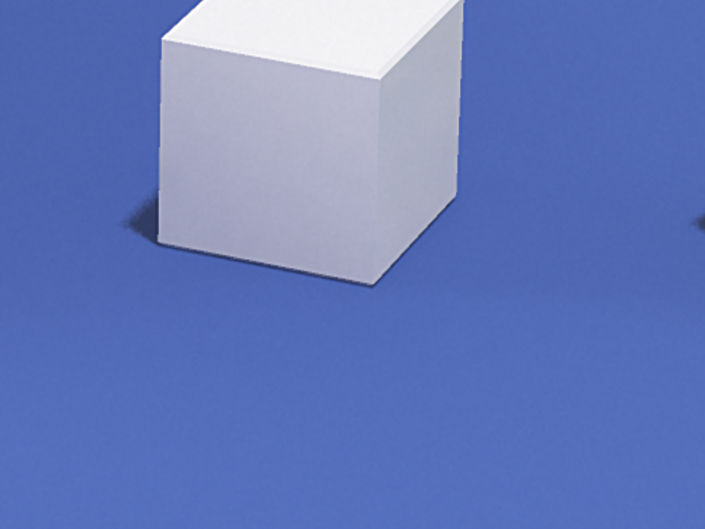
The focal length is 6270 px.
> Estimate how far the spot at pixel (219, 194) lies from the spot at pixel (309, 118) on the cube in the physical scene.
about 20 millimeters
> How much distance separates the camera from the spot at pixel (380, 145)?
about 910 millimeters
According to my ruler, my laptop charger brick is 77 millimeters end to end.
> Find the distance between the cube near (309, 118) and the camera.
about 911 millimeters
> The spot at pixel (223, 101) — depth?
about 916 millimeters
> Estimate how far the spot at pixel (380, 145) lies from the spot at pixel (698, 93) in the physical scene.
about 91 millimeters
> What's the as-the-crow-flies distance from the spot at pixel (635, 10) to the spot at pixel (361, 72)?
about 119 millimeters
